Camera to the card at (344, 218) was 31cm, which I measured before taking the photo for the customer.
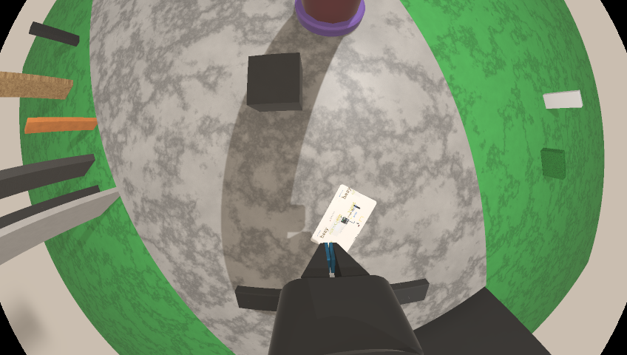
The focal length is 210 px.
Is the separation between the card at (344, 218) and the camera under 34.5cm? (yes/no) yes
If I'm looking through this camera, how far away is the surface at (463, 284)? around 34.1cm
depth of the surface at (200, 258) around 32.7cm
